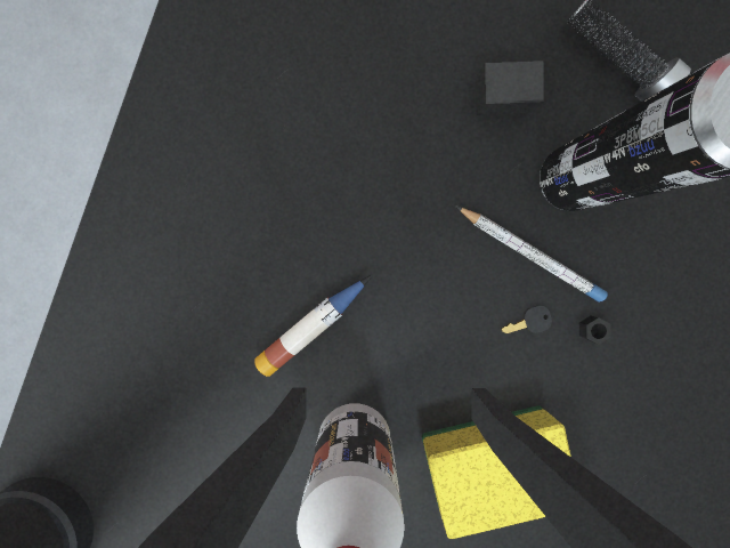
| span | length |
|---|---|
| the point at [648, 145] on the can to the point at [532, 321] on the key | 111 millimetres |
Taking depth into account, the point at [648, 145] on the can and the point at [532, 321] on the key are 111 millimetres apart.
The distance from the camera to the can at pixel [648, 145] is 125 millimetres.
